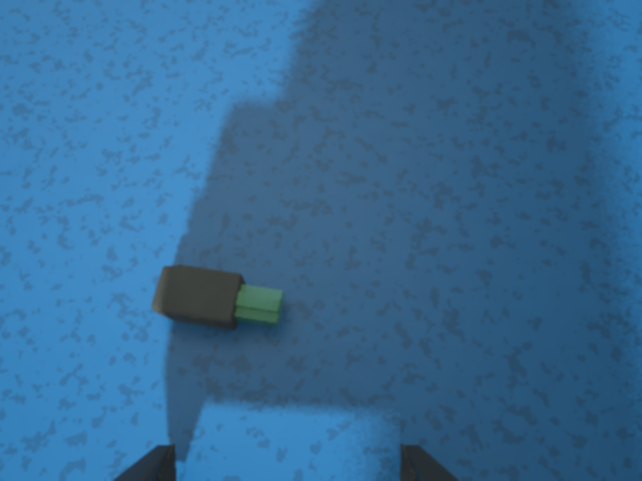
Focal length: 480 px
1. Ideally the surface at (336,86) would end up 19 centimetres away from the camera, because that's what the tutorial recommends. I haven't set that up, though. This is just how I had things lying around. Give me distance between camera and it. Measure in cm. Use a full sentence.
The depth of the surface at (336,86) is 22 centimetres.
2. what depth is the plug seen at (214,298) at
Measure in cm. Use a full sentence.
The plug seen at (214,298) has a depth from the camera of 16 centimetres.
